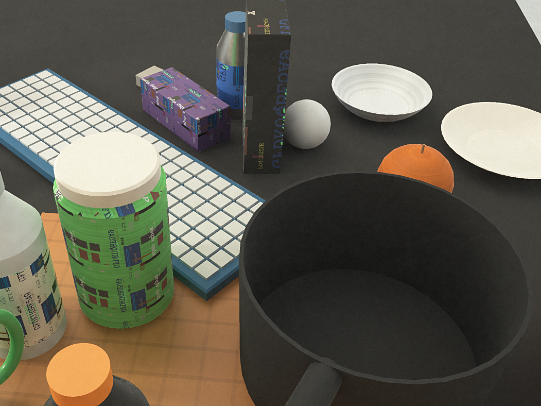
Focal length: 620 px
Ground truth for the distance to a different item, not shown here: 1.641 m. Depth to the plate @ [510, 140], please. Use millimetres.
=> 761
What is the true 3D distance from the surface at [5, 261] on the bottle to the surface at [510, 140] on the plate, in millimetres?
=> 592
